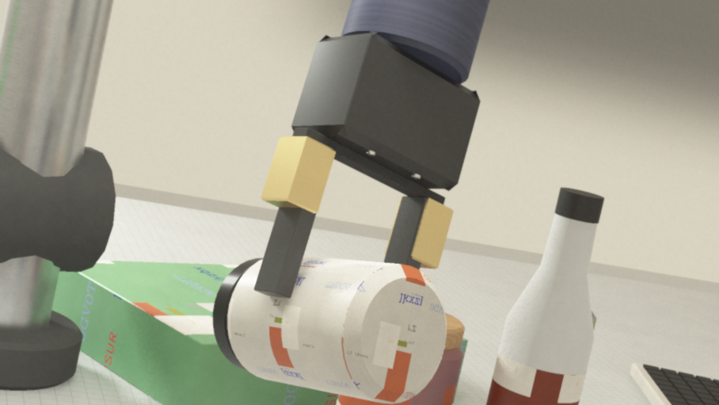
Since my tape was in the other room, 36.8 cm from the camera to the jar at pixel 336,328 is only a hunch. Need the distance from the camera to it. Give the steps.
Real size ≈ 6.6 cm
Opposite edges: (316, 389), (342, 259)
Size in the image = √((342 − 316)² + (389 − 259)²) = 133 px
Focal length ≈ 1340 px
Distance from the camera = focal length × real size / size in the image = 1340 × 6.6 / 133 = 66.5 cm
